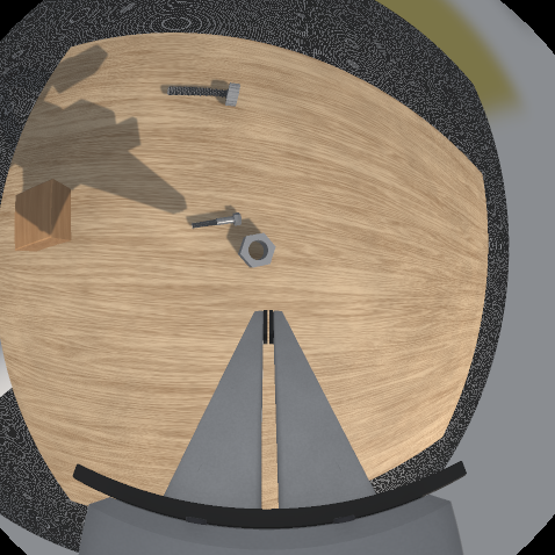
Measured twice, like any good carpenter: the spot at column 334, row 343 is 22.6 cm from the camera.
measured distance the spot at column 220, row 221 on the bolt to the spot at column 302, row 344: 13.6 cm
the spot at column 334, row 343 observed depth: 22.6 cm
